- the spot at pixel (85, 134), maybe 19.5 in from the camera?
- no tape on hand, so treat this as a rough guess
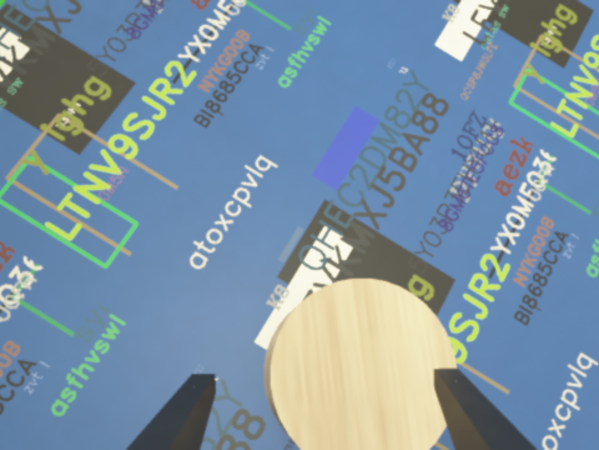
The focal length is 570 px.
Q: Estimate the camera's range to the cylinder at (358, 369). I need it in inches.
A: ~7 in
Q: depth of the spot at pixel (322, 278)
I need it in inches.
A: ~8.6 in
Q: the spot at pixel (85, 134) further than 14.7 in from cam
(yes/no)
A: No
